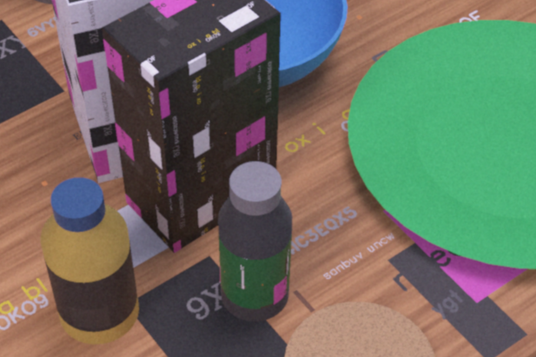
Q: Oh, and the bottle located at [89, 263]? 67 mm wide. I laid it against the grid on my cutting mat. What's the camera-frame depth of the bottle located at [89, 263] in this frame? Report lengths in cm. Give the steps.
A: Real size = 6.7 cm (as stated)
Opposite edges: (47, 270), (130, 251)
Size in pixels = √((130 - 47)² + (270 - 251)²) = 85 px
Focal length ≈ 1140 px
Distance = focal length × real size / size in pixels = 1140 × 6.7 / 85 = 89.9 cm
